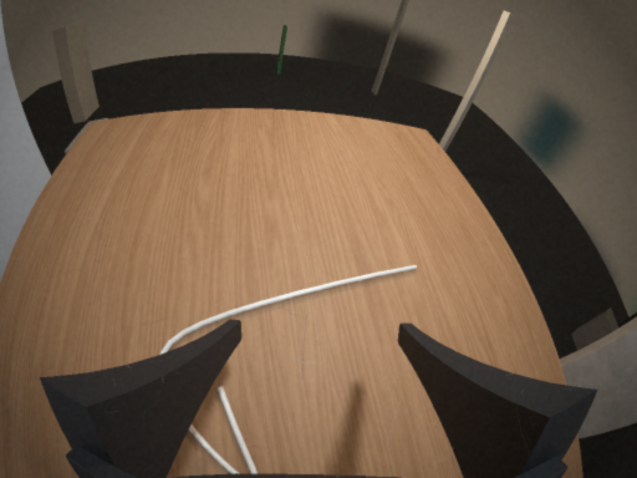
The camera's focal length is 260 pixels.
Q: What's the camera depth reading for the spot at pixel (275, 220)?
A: Roughly 246 mm from the viewpoint.
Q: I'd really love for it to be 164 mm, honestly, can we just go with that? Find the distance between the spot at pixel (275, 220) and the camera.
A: It's 246 mm away.
